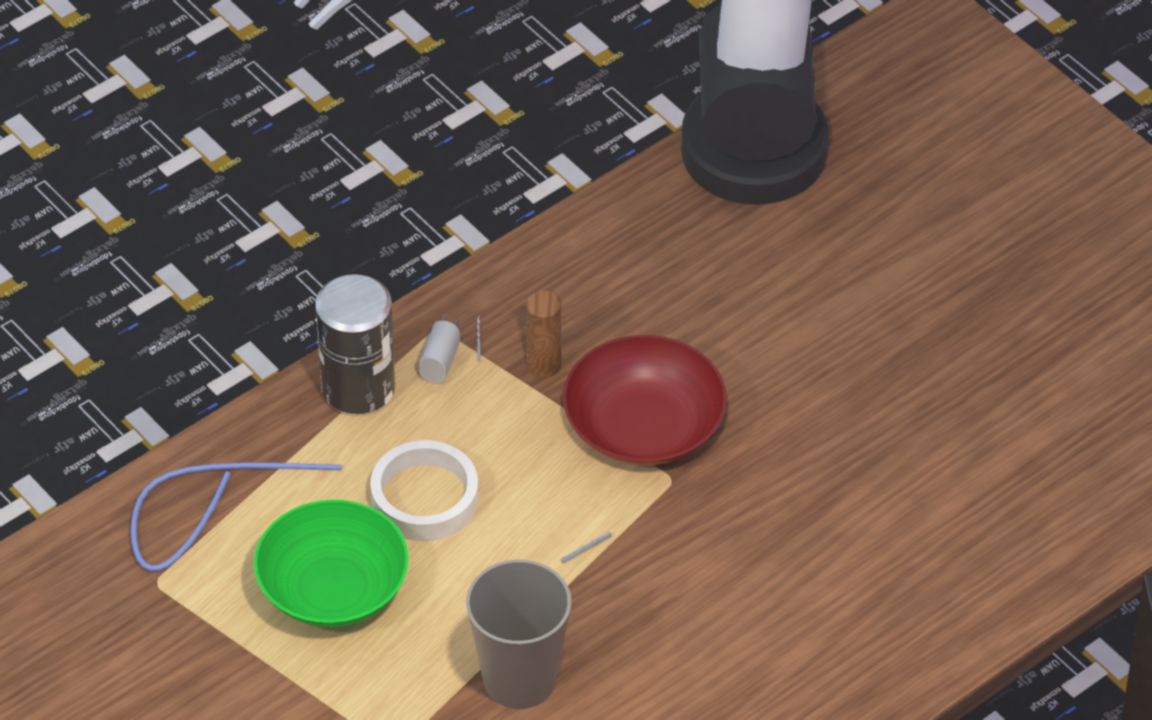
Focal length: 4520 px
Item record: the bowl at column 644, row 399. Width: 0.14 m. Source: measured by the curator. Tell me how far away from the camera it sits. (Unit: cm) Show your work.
Physical size = 14.0 cm (your figure)
Endpoints: (563, 400), (726, 400)
Apparent size = 726 - 563 = 163 px
Depth = focal length * physical size / apparent size = 4520 * 14.0 / 163 = 388.2 cm
